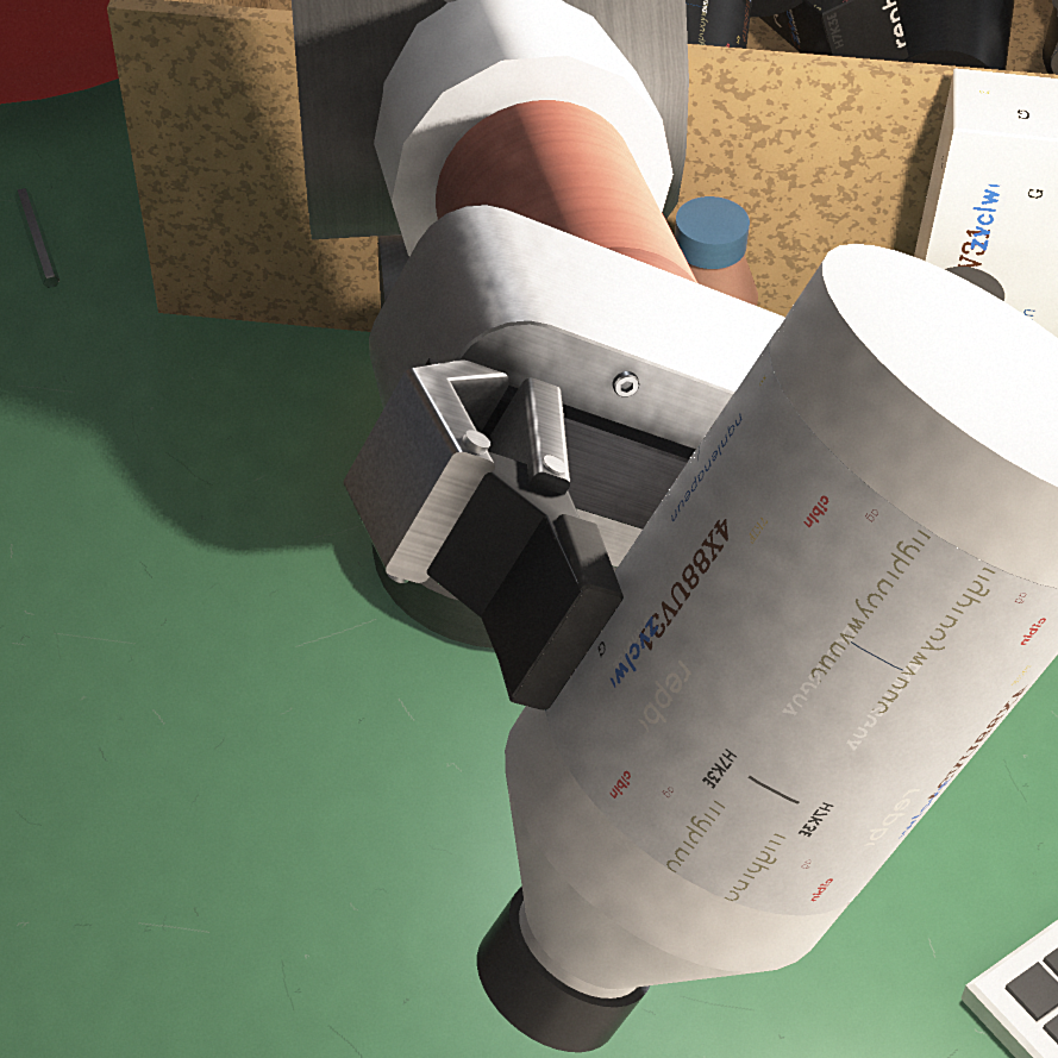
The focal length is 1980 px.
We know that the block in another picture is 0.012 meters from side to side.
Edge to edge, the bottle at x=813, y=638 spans 0.06 meters.
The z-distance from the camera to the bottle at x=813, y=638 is 0.29 meters.
